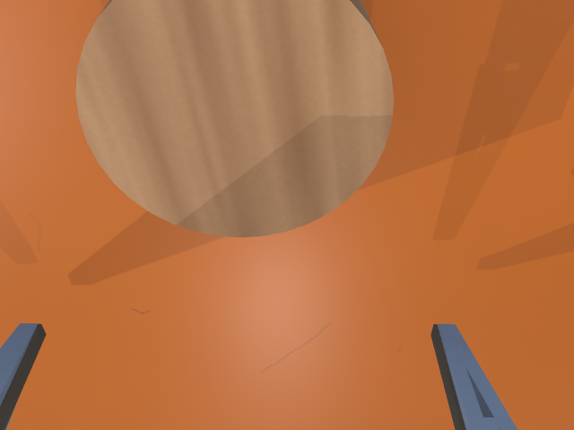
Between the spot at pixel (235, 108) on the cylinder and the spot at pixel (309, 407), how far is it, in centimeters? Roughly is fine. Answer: 13
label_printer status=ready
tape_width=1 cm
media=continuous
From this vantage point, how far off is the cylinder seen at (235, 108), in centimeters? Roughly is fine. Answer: 8
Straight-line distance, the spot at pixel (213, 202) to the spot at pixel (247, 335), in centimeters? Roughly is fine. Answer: 7
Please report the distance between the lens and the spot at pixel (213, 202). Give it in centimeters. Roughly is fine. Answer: 9
